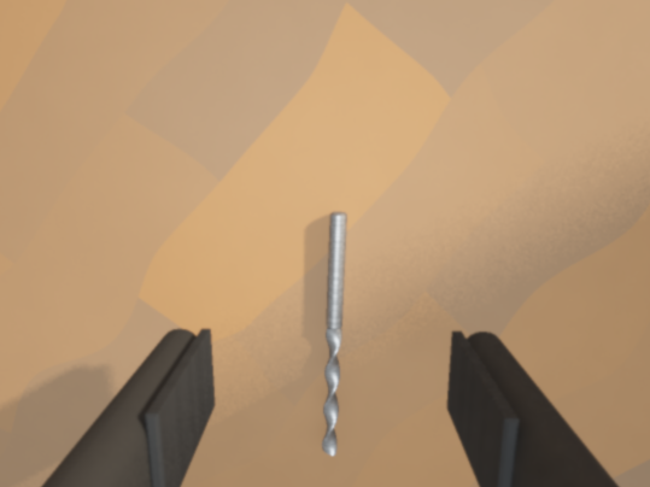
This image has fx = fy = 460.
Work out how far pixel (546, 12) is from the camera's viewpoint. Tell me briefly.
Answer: Looks like 96 millimeters.
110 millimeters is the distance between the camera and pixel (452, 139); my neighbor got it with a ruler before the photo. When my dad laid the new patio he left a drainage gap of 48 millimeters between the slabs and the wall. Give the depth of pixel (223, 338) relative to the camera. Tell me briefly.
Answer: 123 millimeters.
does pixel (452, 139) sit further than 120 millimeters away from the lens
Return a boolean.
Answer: false
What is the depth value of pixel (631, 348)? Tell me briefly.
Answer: 120 millimeters from the camera.
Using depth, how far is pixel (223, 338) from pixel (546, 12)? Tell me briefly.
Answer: It comes to 111 millimeters.
